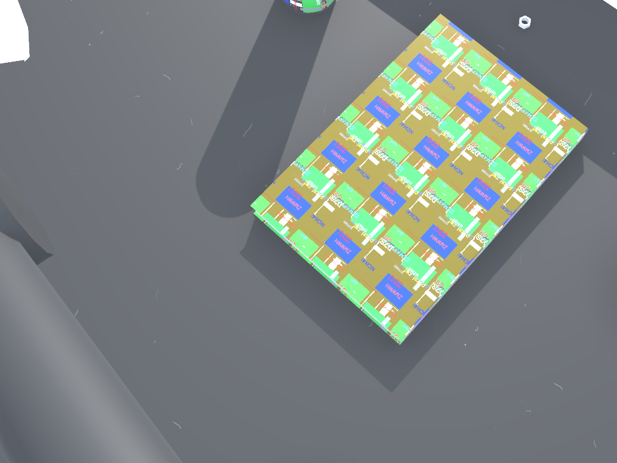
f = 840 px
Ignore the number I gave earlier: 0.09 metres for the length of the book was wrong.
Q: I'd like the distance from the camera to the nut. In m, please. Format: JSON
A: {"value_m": 0.76}
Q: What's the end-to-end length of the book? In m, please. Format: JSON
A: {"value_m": 0.24}
